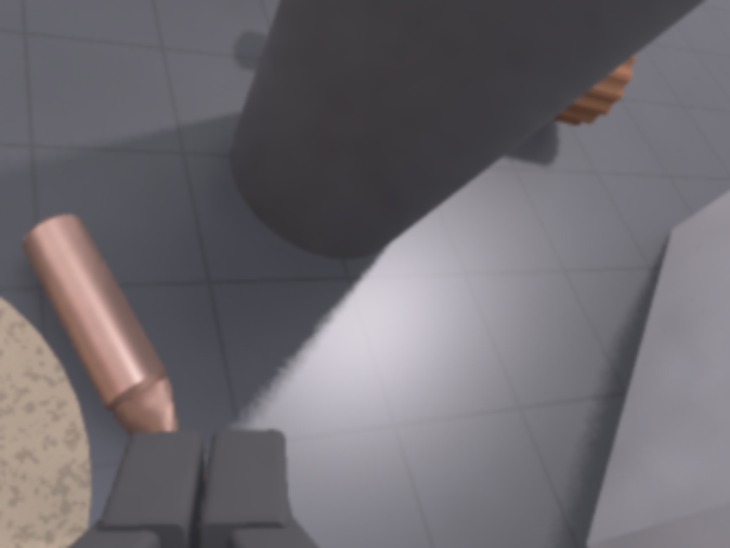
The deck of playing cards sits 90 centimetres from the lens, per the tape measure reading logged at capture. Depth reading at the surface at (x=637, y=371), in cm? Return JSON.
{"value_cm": 21}

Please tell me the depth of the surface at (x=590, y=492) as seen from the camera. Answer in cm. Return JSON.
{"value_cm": 18}

